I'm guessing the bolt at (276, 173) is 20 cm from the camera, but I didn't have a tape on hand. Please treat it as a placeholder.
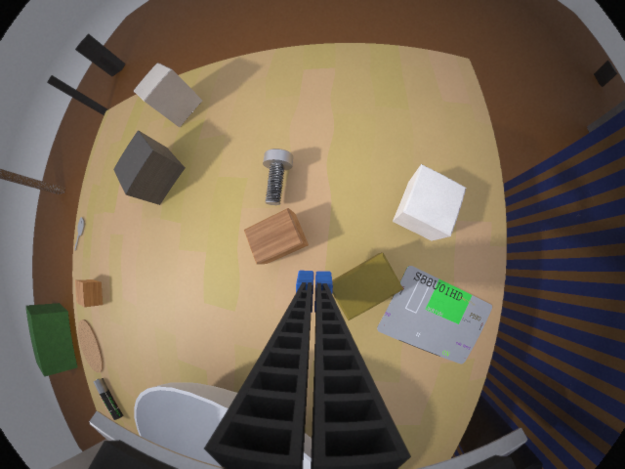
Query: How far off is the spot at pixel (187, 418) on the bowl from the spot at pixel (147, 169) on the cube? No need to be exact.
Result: 25 cm
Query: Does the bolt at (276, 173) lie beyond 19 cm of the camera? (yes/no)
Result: no
